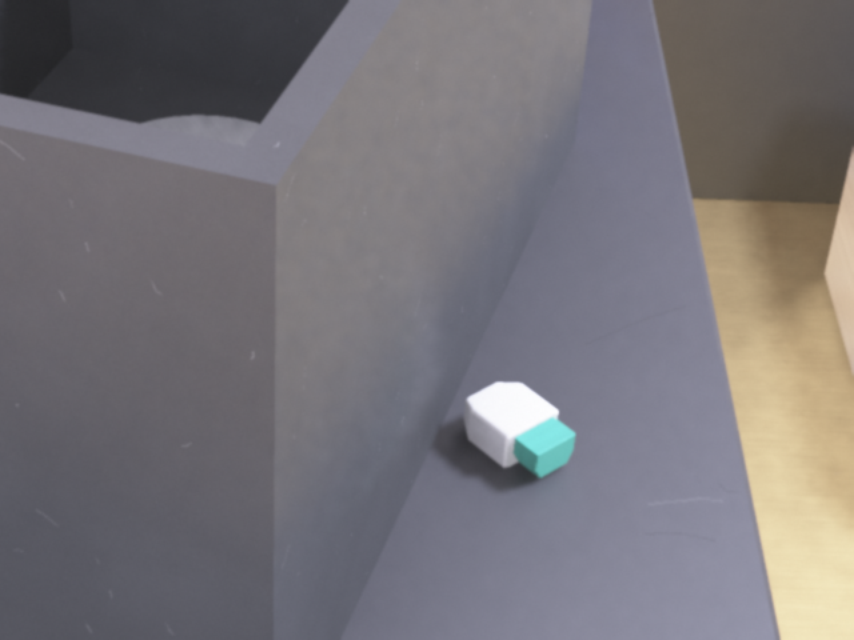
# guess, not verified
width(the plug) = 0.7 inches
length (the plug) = 1.2 inches.
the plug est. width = 0.9 inches.
